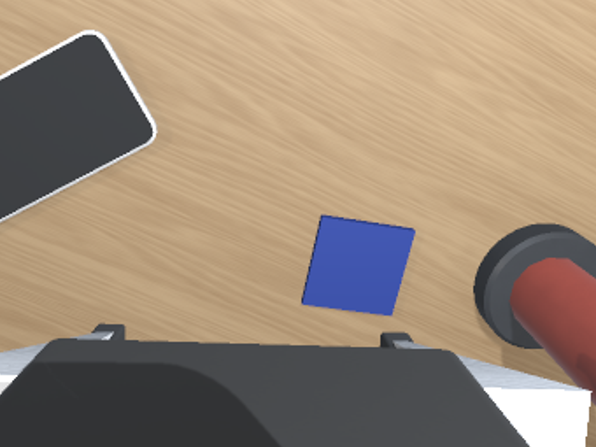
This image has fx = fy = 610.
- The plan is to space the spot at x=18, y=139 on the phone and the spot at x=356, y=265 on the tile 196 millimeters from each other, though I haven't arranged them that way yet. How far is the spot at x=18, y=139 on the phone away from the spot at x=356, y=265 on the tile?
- 230 millimeters
